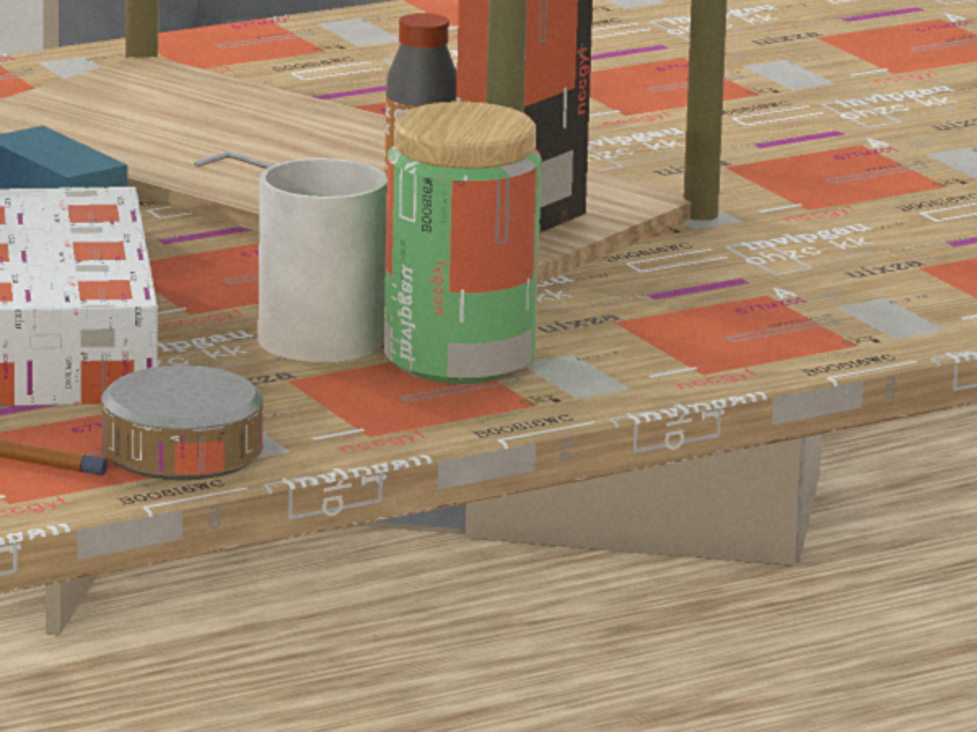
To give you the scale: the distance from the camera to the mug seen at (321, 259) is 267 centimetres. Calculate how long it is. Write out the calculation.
Distance = 267.0 cm (your figure)
Edges: (323, 158), (323, 361)
Size in the image = 361 - 158 = 203 px
Focal length ≈ 4770 px
Real size = distance * size in the image / focal length = 267.0 * 203 / 4770 = 11.4 cm
